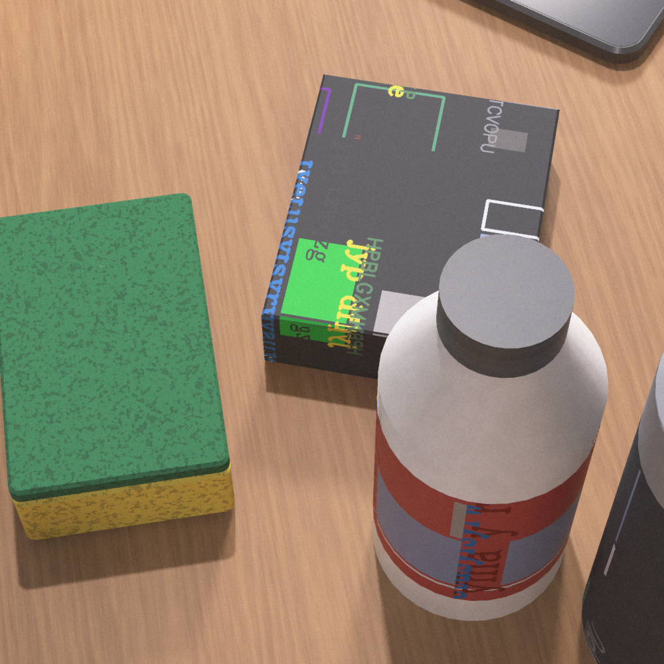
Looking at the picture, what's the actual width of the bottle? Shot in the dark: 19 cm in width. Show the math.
Depth ≈ 39.9 cm
Endpoints: (376, 421), (597, 433)
Size in the image = sqrt((597 - 376)^2 + (433 - 421)^2) = 221 px
Focal length ≈ 1660 px
Physical size = depth * size in the image / focal length = 39.9 * 221 / 1660 = 5.3 cm
